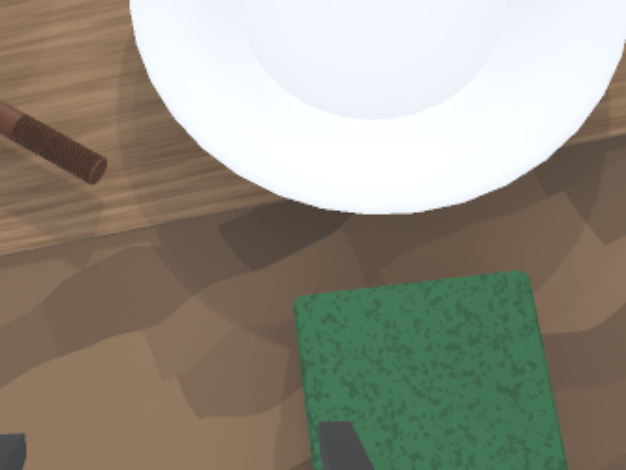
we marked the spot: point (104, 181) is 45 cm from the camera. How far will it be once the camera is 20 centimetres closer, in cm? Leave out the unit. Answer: 25
